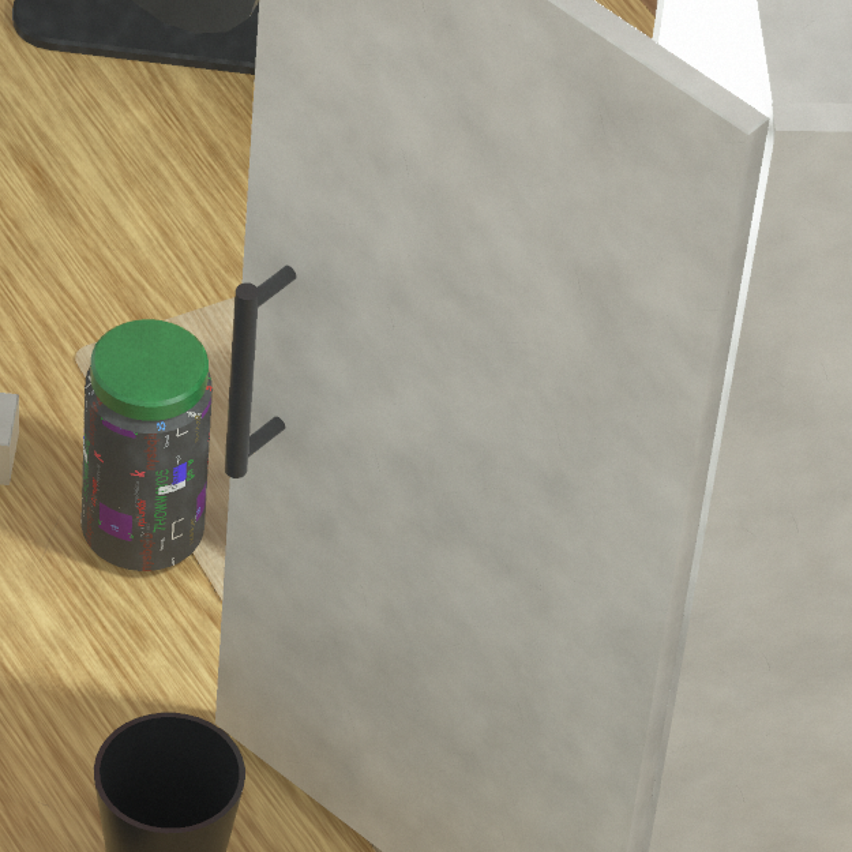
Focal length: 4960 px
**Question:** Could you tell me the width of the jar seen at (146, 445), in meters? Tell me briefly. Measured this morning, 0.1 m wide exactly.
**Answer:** 0.1 m wide.

